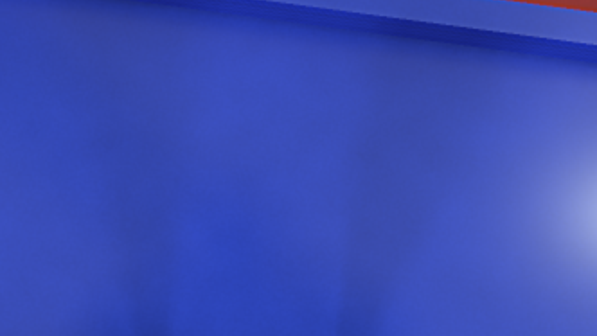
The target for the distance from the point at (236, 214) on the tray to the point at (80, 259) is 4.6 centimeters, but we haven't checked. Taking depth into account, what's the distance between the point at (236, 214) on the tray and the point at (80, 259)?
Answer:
Somewhere around 4.1 centimeters.
